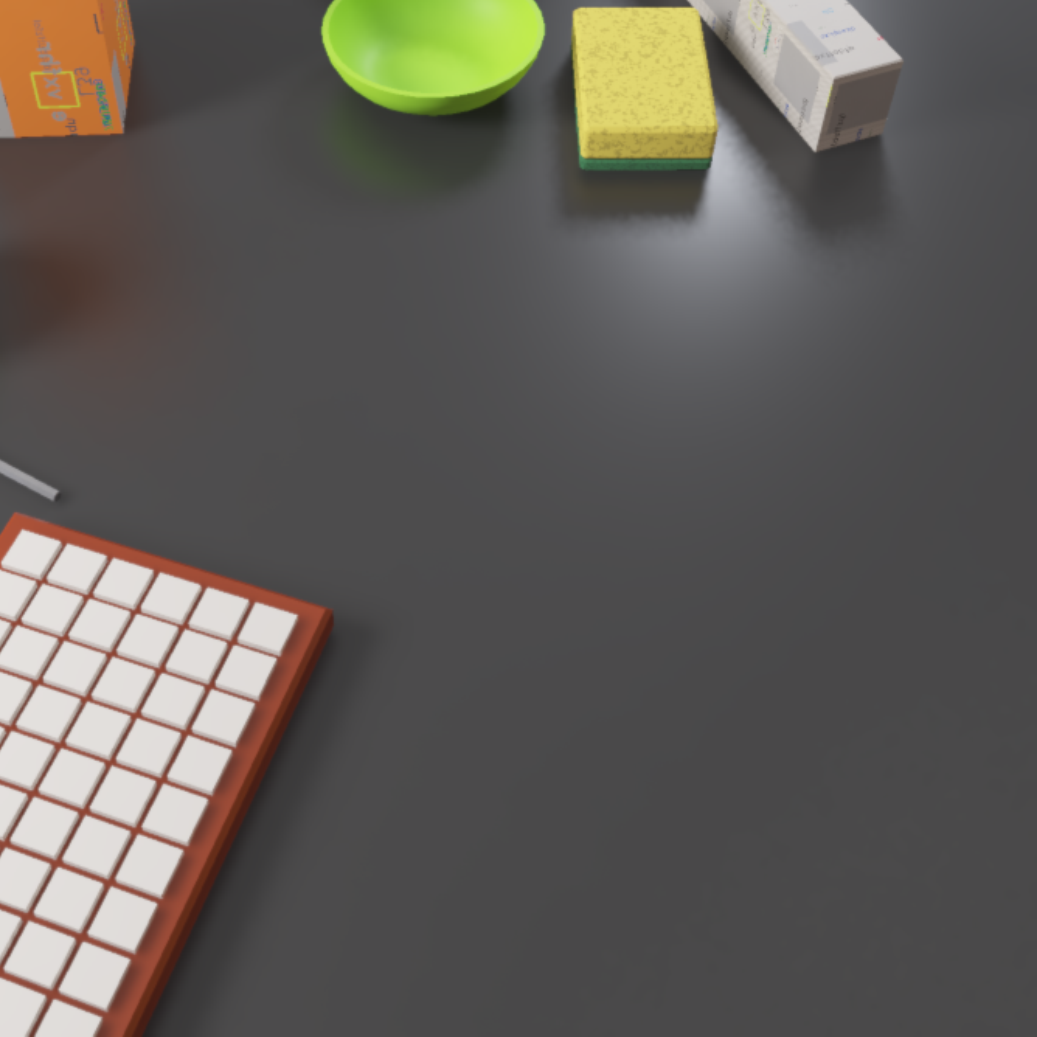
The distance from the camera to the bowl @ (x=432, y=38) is 774 mm.
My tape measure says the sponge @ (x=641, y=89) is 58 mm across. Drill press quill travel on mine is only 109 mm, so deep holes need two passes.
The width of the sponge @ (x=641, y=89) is 58 mm.
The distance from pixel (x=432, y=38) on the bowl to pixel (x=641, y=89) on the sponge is 111 mm.
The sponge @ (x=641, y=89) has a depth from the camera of 660 mm.
